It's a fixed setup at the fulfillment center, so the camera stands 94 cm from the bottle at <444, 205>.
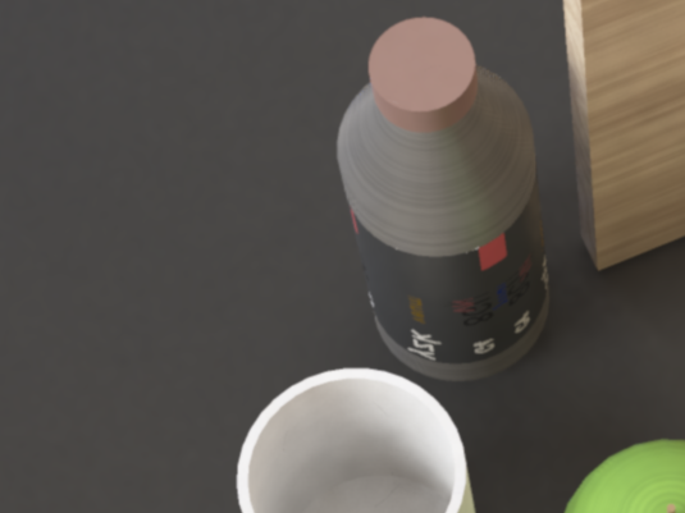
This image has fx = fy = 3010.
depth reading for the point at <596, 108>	95.6 cm
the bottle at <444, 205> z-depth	94 cm
